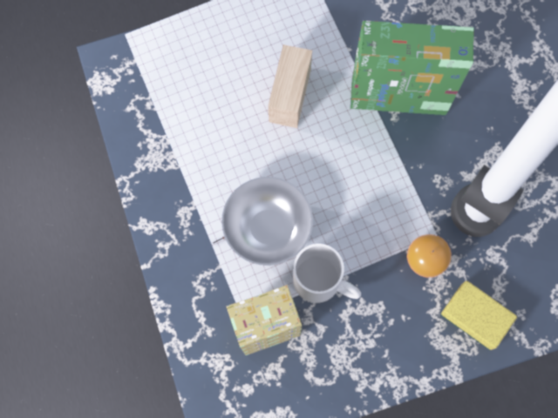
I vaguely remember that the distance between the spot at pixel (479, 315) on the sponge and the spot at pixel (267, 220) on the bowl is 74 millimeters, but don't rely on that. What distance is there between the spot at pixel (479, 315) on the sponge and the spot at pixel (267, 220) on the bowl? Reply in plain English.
Estimated: 368 millimeters.
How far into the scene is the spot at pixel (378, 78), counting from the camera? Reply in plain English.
Estimated at 1312 millimeters.
